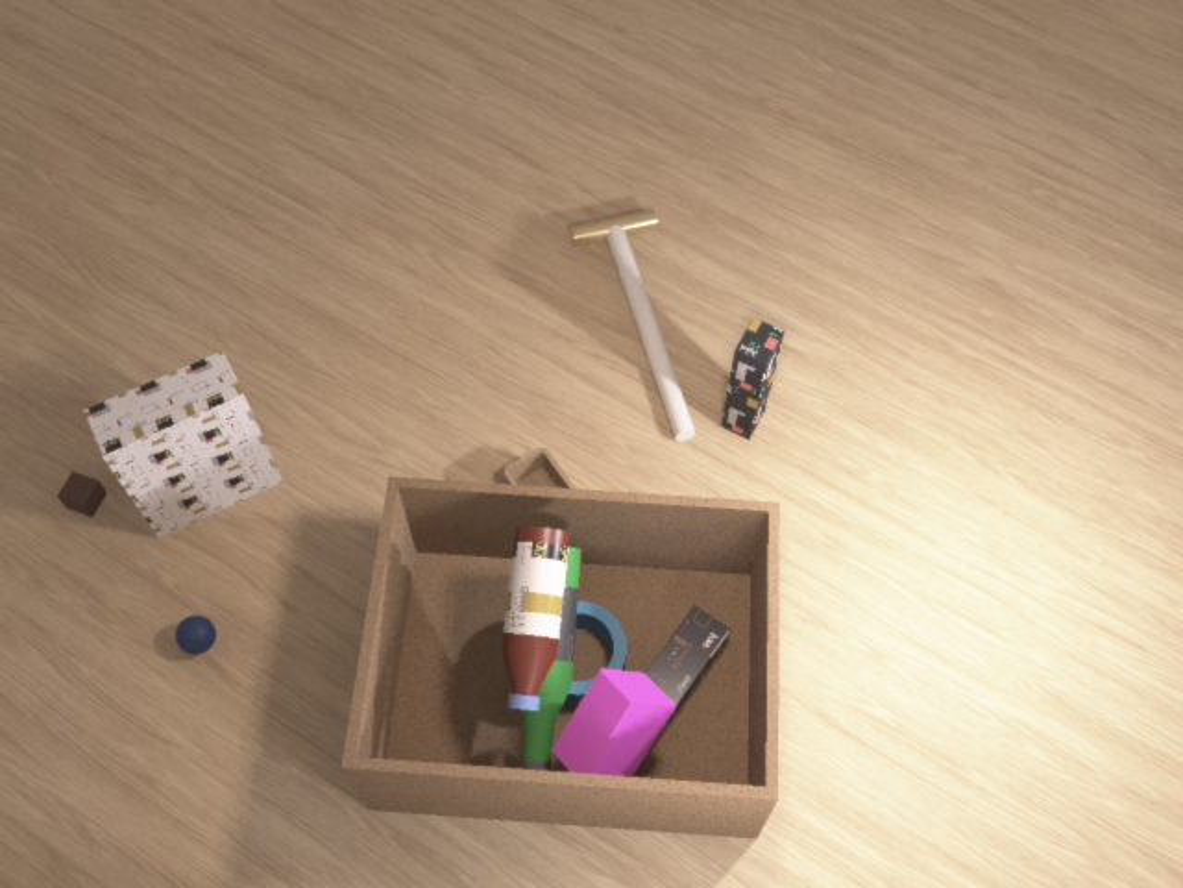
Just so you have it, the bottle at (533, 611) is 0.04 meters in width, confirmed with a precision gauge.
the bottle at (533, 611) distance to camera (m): 0.98
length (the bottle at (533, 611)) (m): 0.13
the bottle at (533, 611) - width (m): 0.04
